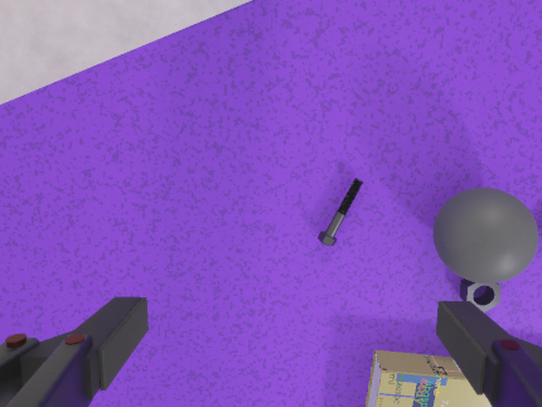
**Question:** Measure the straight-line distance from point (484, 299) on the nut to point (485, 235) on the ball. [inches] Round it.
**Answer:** 4

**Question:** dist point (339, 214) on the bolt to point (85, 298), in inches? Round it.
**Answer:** 8

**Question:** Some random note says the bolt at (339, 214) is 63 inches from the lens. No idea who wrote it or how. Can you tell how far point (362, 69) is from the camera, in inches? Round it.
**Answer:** 12

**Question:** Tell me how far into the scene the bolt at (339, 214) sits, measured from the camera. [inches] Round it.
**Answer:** 12

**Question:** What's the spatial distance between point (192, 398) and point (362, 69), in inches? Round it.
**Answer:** 12

